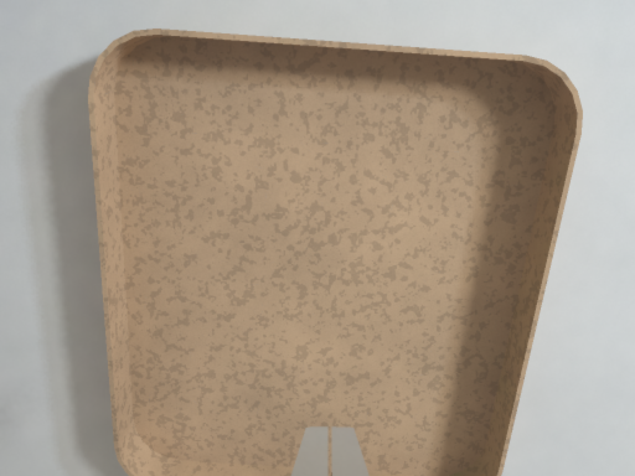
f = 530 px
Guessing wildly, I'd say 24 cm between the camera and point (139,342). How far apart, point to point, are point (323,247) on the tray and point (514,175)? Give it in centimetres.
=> Approximately 9.3 cm.
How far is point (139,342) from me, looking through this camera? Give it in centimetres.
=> Approximately 26.9 cm.
